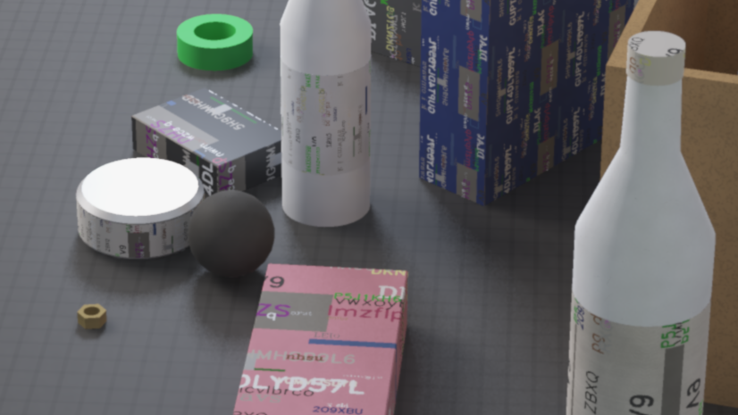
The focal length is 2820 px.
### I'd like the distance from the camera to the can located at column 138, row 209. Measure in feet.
6.1 feet

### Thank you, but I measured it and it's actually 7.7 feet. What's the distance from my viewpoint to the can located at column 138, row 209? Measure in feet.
7.7 feet

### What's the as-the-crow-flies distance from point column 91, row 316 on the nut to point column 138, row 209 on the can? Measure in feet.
0.4 feet

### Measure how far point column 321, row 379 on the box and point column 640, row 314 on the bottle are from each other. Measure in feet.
1 foot

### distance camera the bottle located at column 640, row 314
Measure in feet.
6.3 feet

